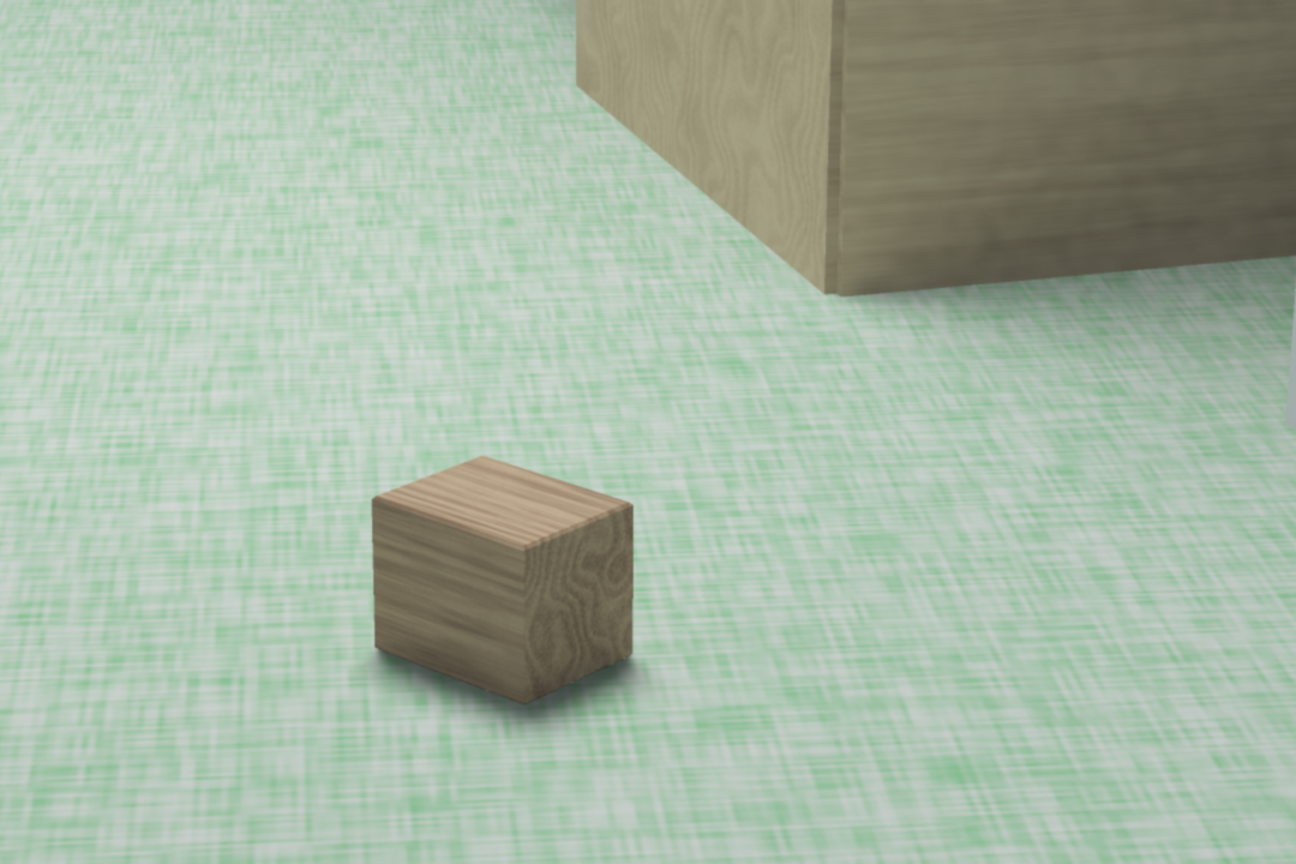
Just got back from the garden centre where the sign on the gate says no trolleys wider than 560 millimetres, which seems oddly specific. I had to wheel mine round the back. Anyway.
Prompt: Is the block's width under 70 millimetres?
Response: yes

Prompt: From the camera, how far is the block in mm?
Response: About 670 millimetres.

